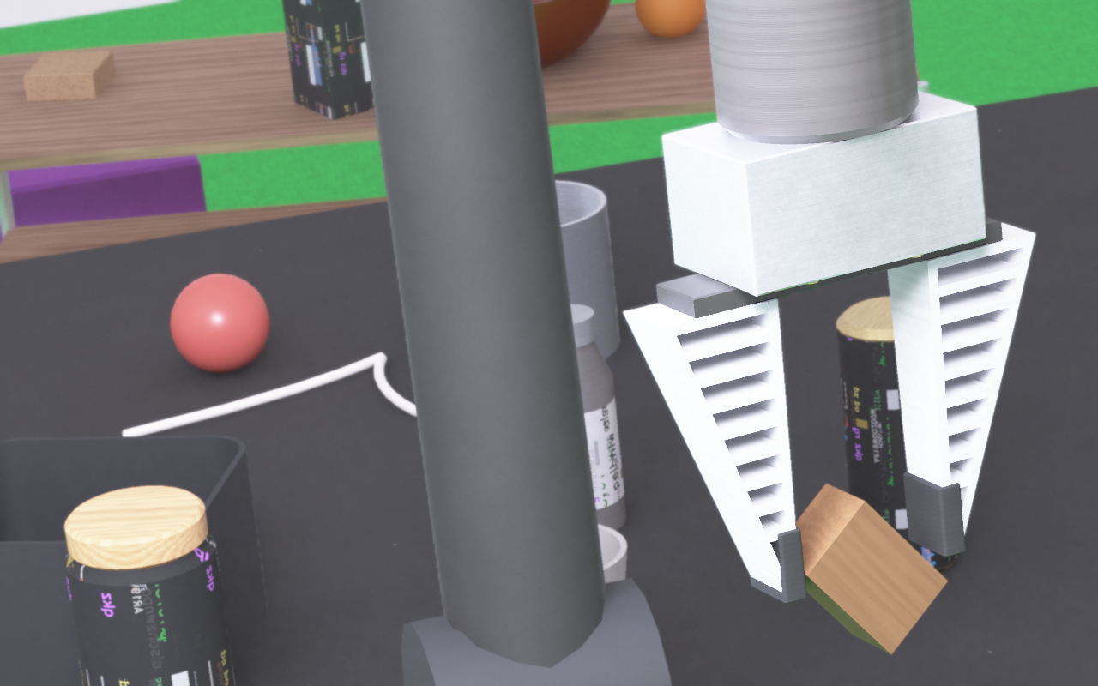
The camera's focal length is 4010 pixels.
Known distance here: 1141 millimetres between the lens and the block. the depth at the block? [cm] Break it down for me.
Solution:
Depth ≈ 114.1 cm (from the question)
There's nothing to calculate: the depth is 114.1 cm.
